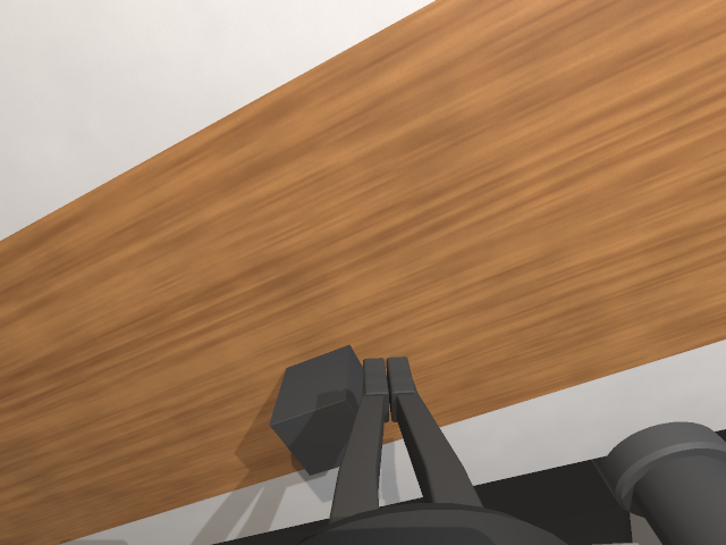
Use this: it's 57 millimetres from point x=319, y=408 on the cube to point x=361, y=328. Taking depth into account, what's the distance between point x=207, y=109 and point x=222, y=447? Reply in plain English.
It comes to 248 millimetres.
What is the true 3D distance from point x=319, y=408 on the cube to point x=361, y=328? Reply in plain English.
Based on your figure, 57 millimetres.
